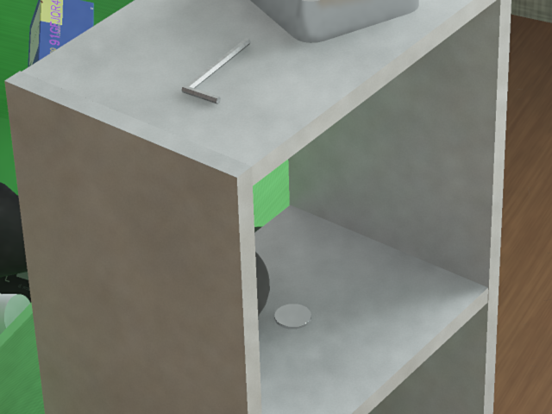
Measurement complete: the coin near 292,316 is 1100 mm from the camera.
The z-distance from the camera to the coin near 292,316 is 1100 mm.
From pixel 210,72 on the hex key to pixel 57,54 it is 75 mm.
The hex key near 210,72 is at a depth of 942 mm.
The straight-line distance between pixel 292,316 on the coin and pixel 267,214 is 294 mm.
